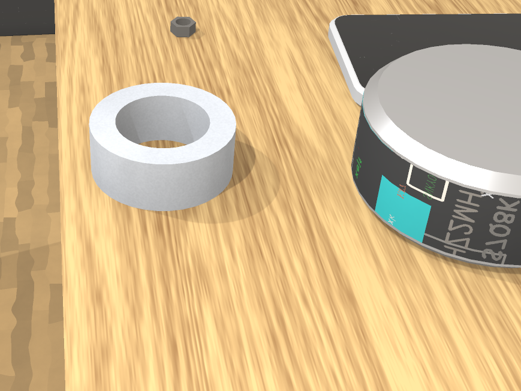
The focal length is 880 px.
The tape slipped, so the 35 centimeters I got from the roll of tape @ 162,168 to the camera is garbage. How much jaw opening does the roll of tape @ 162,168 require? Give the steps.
Depth ≈ 29.1 cm
Endpoints: (90, 146), (234, 146)
Apparent span = 234 − 90 = 144 px
True span = depth × apparent span / focal length = 29.1 × 144 / 880 = 4.8 cm
